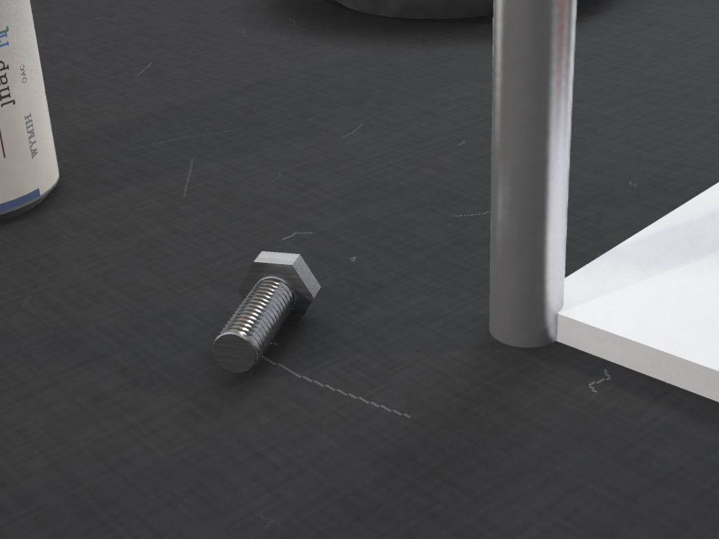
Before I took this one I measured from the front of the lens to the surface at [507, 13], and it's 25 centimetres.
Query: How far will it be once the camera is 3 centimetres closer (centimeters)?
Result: 22 centimetres
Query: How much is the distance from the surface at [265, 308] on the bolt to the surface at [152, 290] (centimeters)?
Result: approximately 5.5 centimetres
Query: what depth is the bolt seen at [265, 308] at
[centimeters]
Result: approximately 28 centimetres
